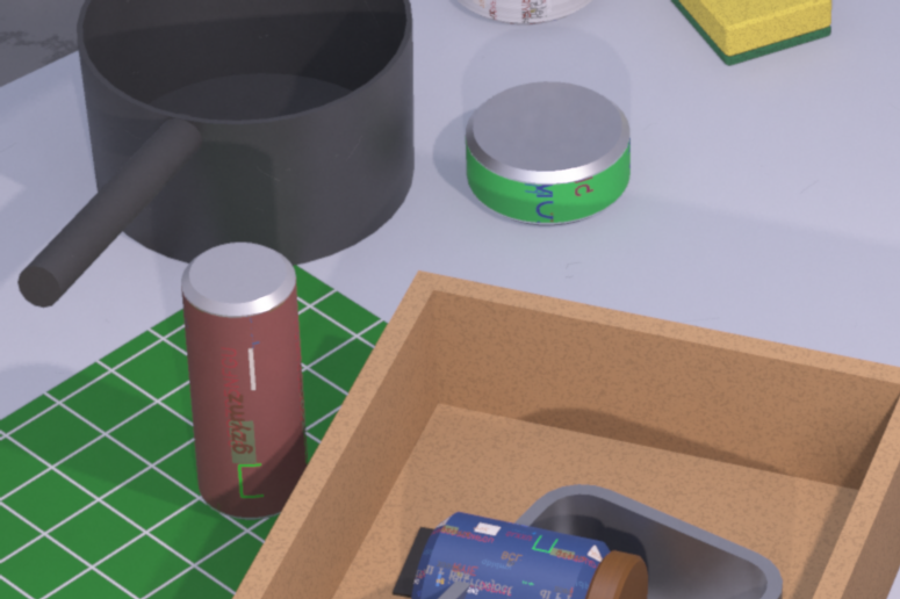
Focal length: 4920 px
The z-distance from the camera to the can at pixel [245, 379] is 7.5 ft.
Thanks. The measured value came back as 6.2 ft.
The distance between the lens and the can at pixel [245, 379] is 6.2 ft.
